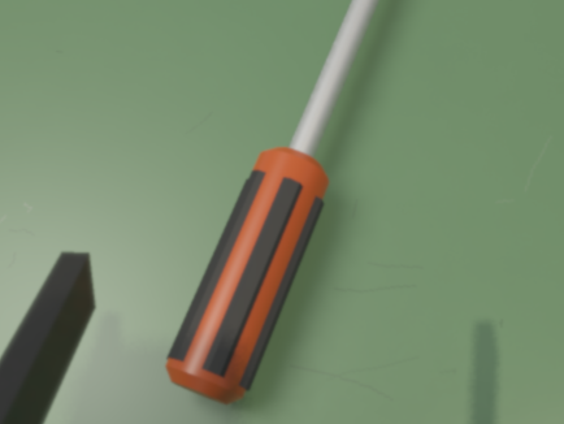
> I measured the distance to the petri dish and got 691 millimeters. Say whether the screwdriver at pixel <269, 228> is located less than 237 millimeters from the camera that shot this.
Yep
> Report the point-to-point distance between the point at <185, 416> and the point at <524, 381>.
Approx. 91 millimeters
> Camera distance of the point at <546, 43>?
Approx. 237 millimeters
